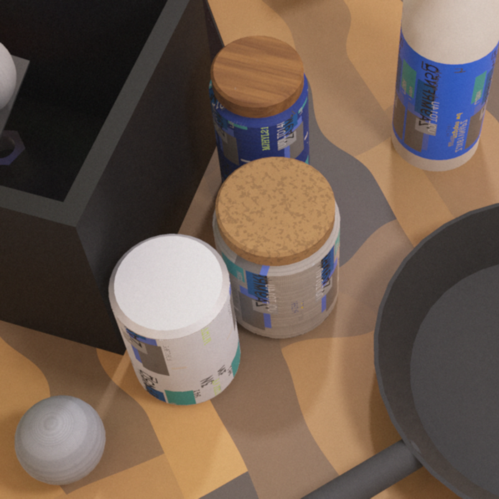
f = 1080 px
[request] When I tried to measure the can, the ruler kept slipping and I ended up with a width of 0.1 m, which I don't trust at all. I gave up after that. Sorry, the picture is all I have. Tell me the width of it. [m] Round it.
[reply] I'd put it at 0.07 m.
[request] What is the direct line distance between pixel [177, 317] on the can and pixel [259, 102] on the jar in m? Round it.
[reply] approx 0.15 m
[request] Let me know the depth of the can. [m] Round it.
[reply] It's about 0.65 m away.
